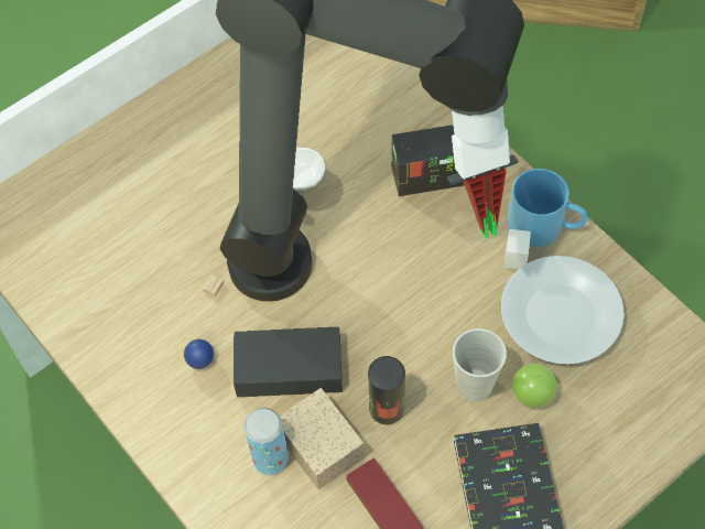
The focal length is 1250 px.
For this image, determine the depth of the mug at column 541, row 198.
Around 2.04 m.
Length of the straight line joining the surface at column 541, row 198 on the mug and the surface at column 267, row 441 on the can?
Around 0.64 m.
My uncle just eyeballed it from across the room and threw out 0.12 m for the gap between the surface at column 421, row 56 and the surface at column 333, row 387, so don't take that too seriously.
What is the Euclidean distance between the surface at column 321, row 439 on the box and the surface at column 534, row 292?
Around 0.43 m.
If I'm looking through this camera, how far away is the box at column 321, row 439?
Around 1.79 m.
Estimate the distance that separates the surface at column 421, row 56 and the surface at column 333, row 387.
Around 0.6 m.
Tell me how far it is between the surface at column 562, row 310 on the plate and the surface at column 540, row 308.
Around 0.03 m.
